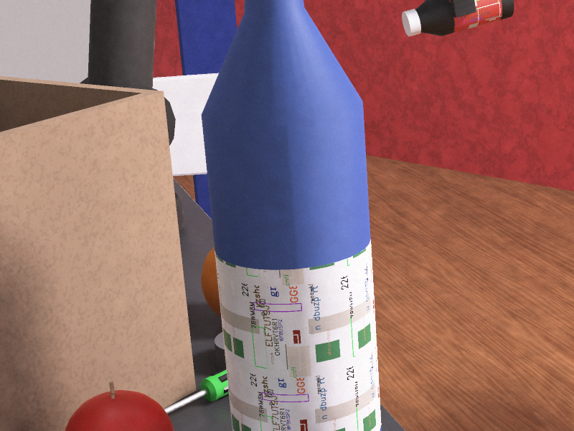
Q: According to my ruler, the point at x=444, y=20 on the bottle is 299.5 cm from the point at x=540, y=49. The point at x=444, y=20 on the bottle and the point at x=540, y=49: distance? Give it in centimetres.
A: 299.5 cm
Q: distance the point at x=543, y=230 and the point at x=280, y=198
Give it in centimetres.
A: 338.3 cm
